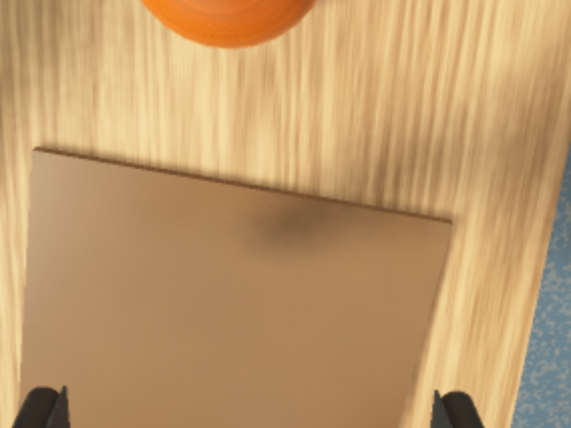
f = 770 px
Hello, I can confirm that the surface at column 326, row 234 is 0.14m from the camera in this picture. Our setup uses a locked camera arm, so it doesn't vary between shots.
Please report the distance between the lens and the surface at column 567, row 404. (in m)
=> roughly 0.154m
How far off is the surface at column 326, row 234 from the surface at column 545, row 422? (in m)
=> roughly 0.062m
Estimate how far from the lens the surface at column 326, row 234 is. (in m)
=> 0.14m
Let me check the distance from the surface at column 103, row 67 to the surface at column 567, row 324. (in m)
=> roughly 0.099m
